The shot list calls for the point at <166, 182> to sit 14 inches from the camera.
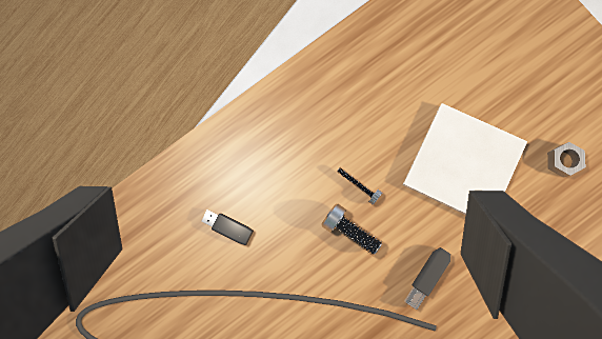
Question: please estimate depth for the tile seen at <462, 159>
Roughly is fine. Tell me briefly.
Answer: 16 inches.

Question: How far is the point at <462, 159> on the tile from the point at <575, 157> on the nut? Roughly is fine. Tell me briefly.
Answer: Around 4 inches, point to point.

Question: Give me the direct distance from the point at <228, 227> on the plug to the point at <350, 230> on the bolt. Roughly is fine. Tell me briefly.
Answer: ~4 inches

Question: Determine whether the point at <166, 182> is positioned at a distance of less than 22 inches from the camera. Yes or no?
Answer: Yes.

